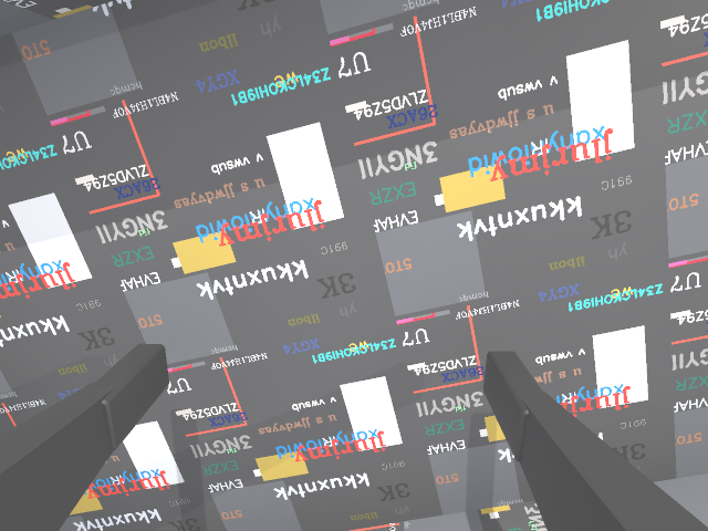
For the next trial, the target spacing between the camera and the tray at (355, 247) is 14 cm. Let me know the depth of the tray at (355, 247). approximately 11.7 cm
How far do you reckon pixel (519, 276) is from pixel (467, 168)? approximately 3.3 cm
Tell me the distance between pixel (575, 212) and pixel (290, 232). approximately 7.6 cm
